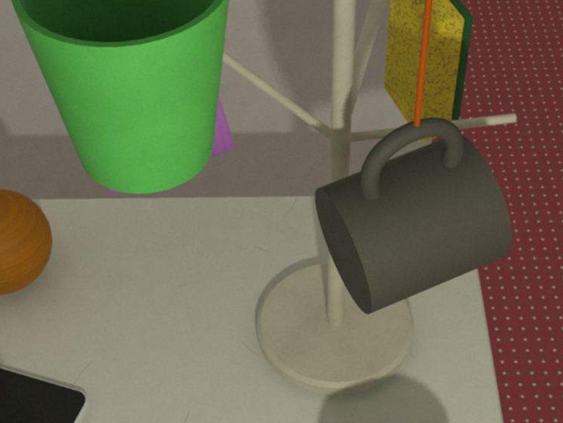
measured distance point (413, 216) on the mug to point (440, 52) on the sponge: 0.234 m
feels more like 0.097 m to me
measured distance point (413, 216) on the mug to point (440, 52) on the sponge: 0.234 m
